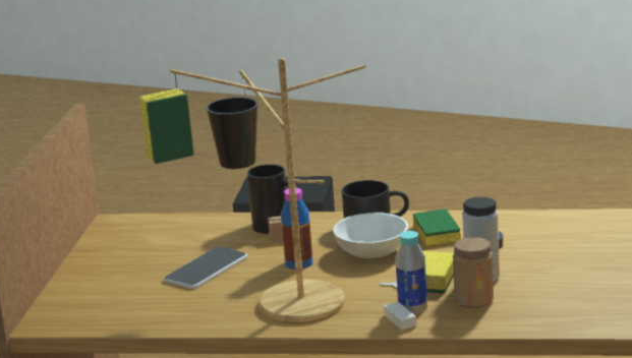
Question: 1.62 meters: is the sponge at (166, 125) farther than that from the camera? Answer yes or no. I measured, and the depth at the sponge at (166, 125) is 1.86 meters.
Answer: Yes

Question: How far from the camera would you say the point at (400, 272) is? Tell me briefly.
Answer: That's 2 meters.

